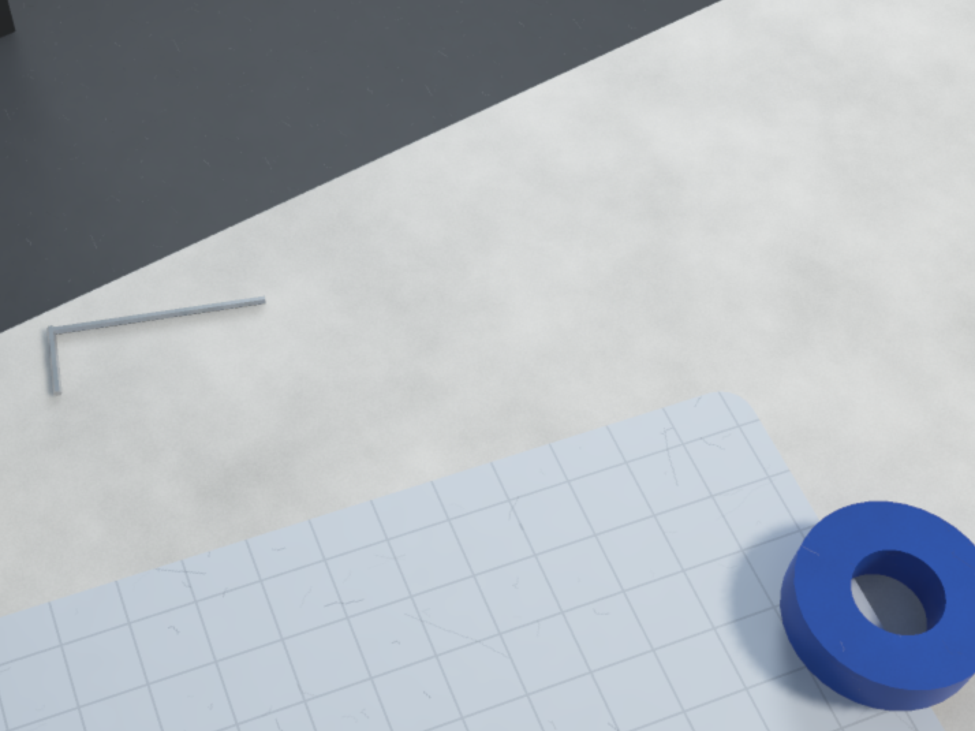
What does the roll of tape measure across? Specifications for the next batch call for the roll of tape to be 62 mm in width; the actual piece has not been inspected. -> Somewhere near 70 mm.
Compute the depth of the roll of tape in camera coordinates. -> Depth: 480 mm.
